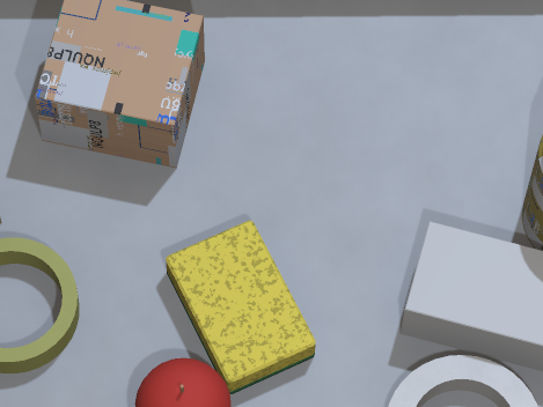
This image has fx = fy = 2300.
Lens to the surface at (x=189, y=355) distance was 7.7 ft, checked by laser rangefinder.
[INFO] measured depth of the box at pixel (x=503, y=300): 7.5 ft.
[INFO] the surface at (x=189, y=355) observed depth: 7.7 ft.
